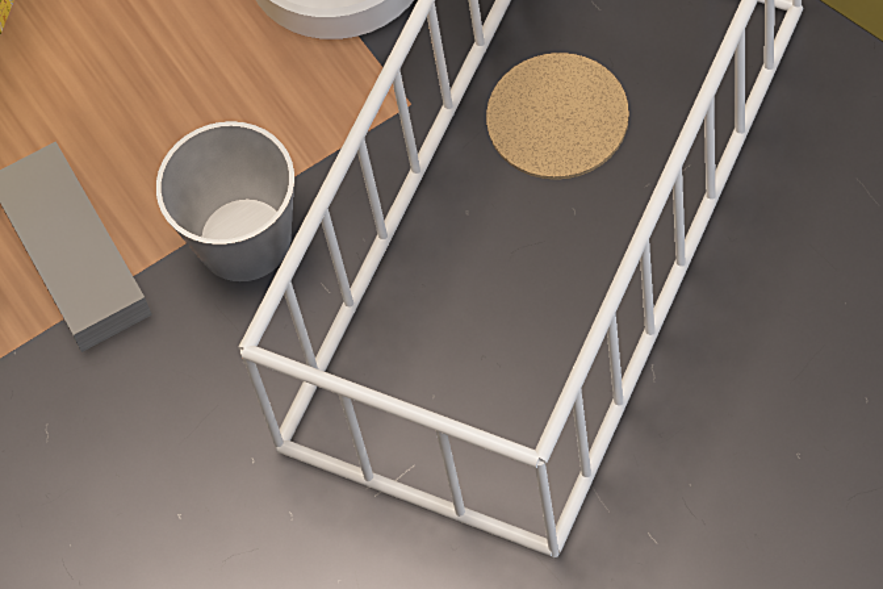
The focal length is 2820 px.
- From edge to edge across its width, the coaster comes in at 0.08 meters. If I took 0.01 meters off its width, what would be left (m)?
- 0.07 meters
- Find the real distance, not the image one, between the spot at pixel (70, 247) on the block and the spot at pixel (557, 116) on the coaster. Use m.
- 0.29 meters
